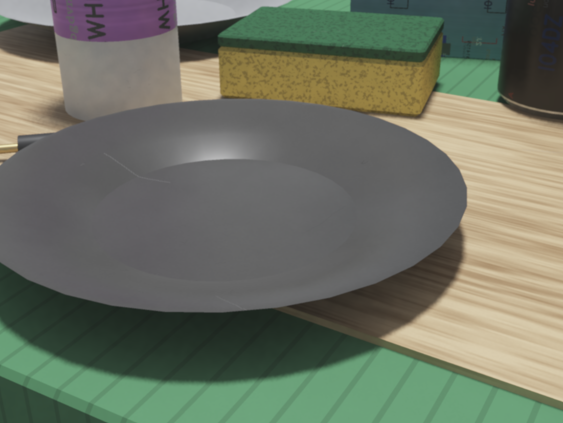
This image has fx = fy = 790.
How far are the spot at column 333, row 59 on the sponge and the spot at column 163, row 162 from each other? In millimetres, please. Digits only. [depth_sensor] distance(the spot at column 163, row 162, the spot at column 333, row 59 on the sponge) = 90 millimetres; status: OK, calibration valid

90

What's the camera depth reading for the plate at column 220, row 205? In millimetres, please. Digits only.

244

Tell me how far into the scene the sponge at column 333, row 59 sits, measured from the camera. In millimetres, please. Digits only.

320

